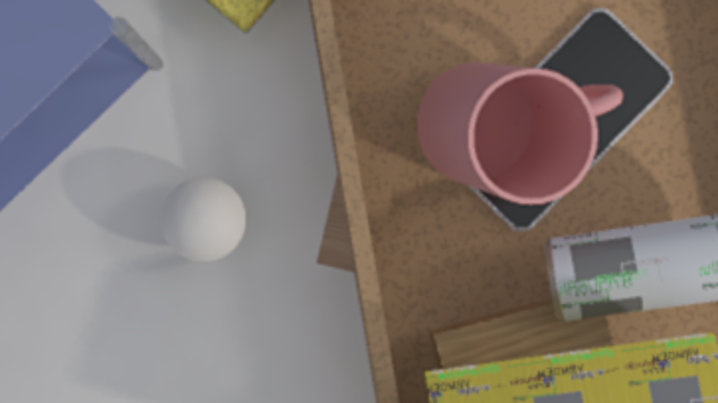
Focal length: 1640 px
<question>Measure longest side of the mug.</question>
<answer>About 11.9 cm.</answer>
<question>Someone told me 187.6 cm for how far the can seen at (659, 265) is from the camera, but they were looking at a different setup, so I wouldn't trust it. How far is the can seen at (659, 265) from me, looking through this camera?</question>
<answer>About 101.2 cm.</answer>
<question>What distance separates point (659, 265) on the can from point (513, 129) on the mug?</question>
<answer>About 14 cm.</answer>
